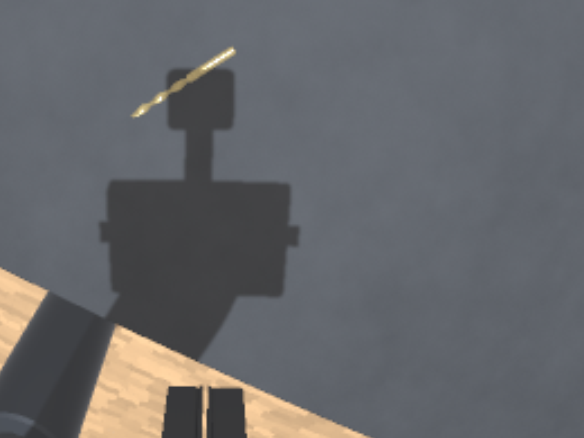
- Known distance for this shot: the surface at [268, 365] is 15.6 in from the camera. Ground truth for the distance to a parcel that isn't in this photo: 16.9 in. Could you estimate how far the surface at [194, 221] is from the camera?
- 14 in.
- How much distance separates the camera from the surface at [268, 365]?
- It's 15.6 in away.
